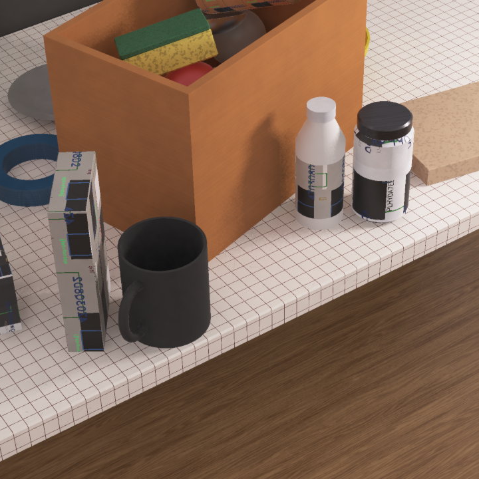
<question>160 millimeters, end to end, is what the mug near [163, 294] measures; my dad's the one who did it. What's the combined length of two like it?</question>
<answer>320 millimeters</answer>
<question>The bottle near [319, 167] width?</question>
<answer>62 millimeters</answer>
